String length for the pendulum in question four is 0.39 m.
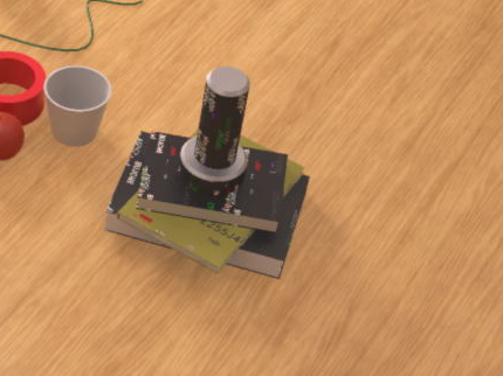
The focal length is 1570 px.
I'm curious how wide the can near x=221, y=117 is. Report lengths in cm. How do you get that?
Depth ≈ 191.2 cm
Edges: (201, 114), (242, 122)
Size in the image = √((242 − 201)² + (122 − 114)²) = 42 px
Real size = depth × size in the image ÷ focal length = 191.2 × 42 ÷ 1570 = 5.1 cm
